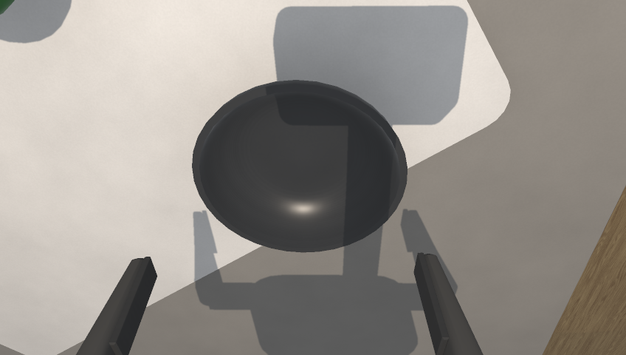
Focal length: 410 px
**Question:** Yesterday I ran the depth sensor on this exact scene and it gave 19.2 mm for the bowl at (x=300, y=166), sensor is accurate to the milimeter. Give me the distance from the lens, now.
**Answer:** I think there's been a mix-up: it looks like 19.2 cm, not 19.2 mm.

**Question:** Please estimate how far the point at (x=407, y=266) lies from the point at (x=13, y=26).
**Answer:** 22.4 cm

